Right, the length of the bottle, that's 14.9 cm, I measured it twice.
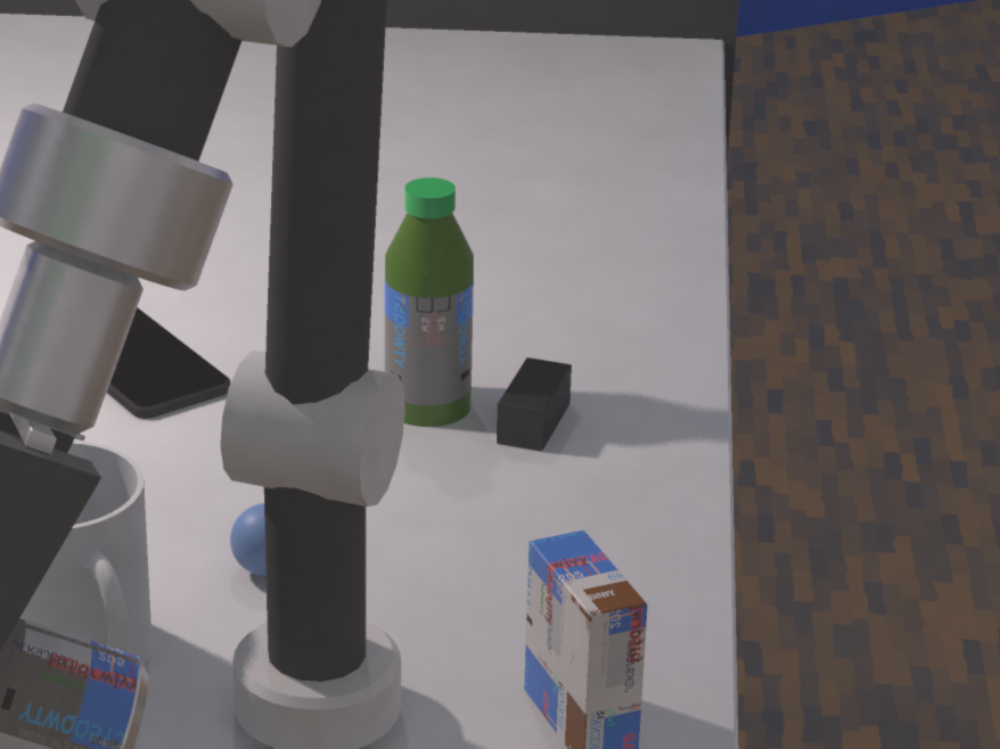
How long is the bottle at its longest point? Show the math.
Real size ≈ 14.9 cm, as given
No estimate is needed, so the answer is 14.9 cm.
